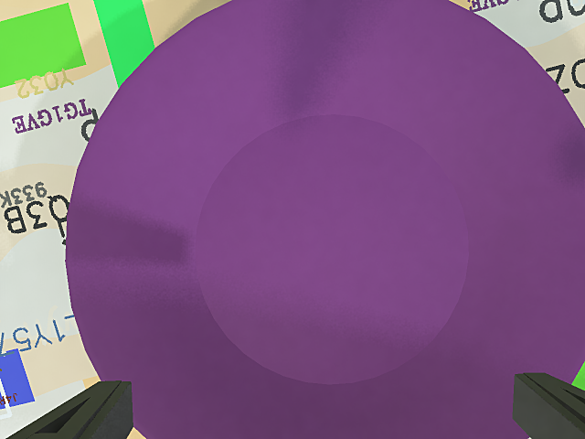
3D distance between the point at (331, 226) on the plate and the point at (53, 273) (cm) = 11.2
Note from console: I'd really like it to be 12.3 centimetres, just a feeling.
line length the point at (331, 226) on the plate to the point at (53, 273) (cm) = 11.2
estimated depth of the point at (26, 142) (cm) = 16.9
